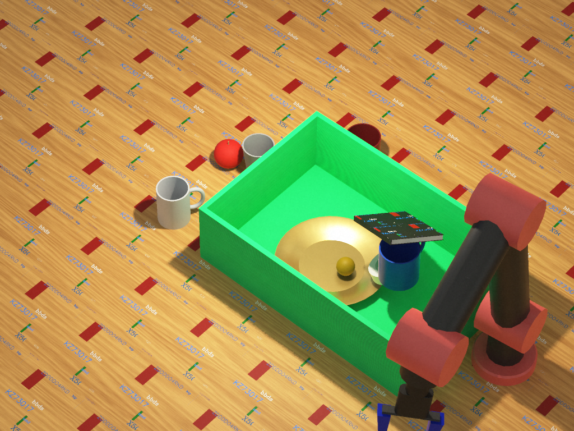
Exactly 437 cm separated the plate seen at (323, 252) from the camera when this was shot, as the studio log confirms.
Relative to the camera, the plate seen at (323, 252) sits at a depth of 437 cm.
